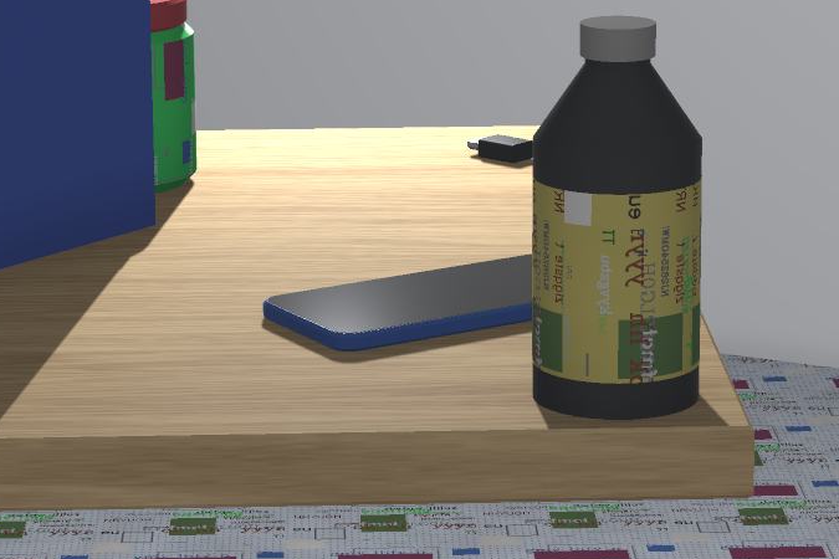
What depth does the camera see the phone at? 4.8 feet
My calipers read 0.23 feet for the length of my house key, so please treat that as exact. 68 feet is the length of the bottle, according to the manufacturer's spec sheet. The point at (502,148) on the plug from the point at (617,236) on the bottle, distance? 1.5 feet
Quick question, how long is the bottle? About 0.5 feet, going by the photo. Is 68 feet a typo?
